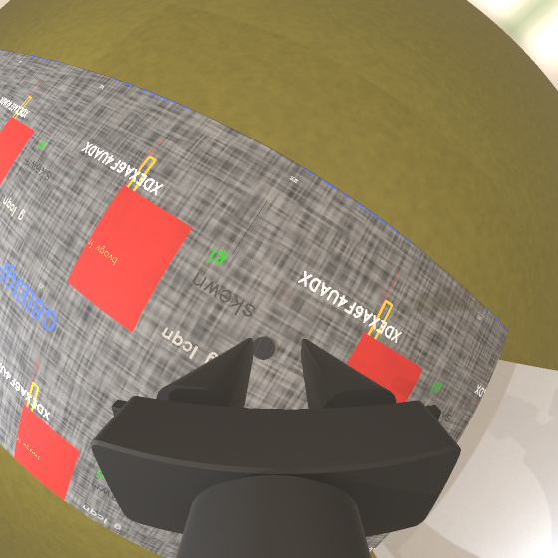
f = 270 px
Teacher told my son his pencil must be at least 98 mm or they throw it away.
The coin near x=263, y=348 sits 245 mm from the camera.
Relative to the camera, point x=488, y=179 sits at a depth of 1150 mm.
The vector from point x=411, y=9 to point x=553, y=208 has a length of 1941 mm.
